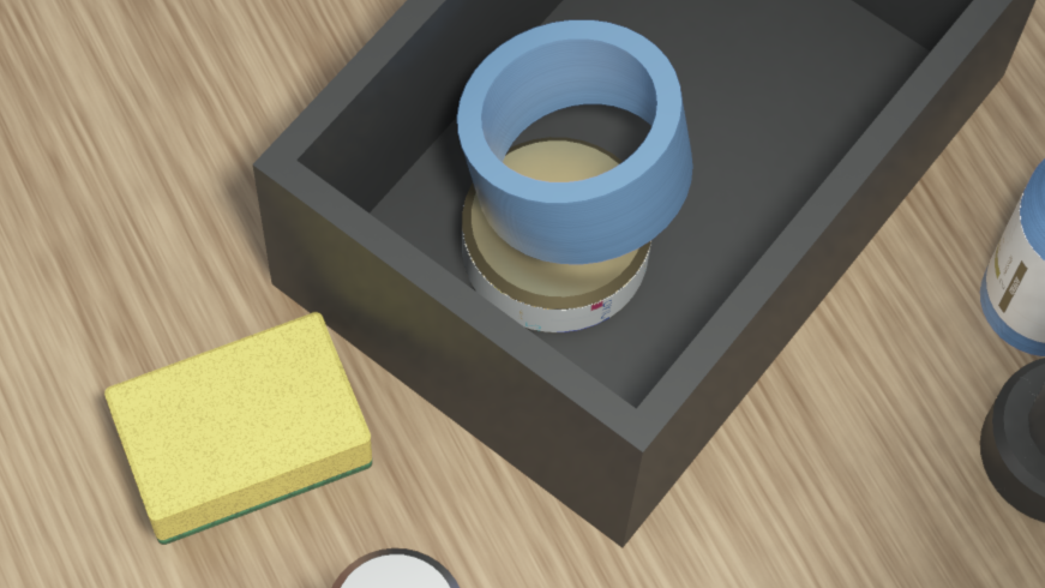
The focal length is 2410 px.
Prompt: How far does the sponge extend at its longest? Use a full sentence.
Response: The longest visible dimension of the sponge is 0.099 m.

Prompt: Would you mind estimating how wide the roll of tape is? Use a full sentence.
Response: The span of the roll of tape from edge to edge is 0.094 m.

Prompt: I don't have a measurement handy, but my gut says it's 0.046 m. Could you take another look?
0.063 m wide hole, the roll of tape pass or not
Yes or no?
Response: no

